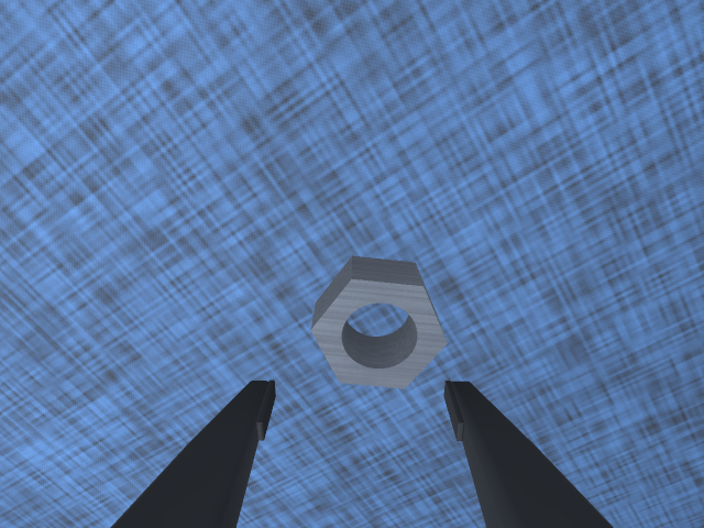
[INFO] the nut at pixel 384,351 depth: 153 mm
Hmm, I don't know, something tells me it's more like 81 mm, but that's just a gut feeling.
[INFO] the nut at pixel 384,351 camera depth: 153 mm
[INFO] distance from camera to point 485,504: 113 mm
